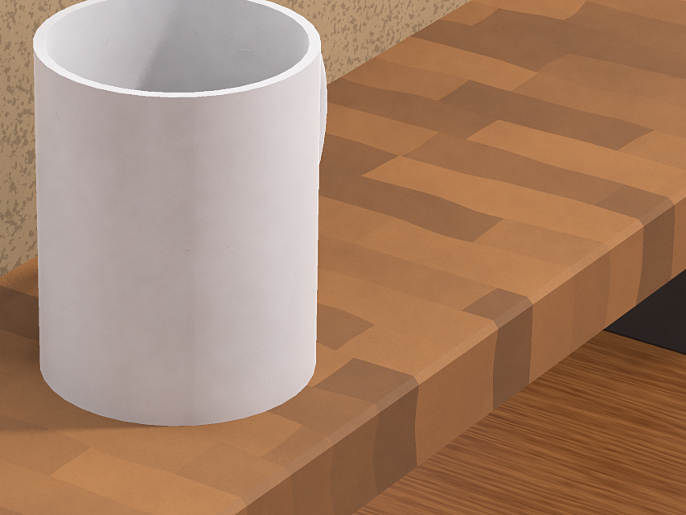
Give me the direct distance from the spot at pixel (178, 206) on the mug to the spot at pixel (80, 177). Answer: 1.1 inches
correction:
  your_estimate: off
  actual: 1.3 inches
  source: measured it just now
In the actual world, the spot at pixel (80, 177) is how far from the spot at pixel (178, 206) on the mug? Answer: 1.3 inches
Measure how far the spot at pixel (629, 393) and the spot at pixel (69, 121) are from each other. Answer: 93.9 inches
